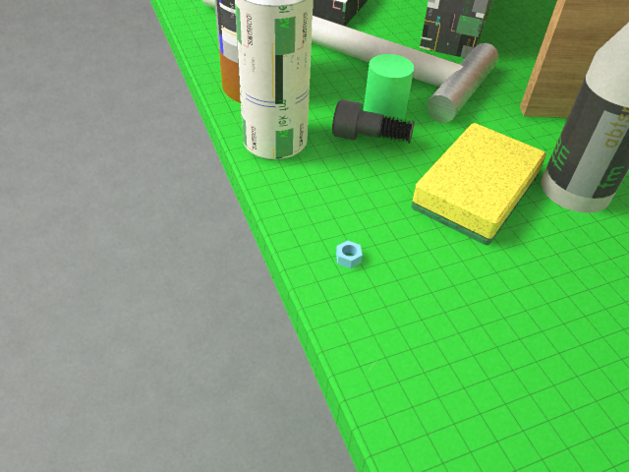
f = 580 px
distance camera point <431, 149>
486mm.
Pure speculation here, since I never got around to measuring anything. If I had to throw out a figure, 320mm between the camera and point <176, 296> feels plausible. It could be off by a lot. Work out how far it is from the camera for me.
Somewhere near 1273mm.
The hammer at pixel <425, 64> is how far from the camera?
Somewhere near 539mm.
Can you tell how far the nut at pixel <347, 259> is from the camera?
387mm or so.
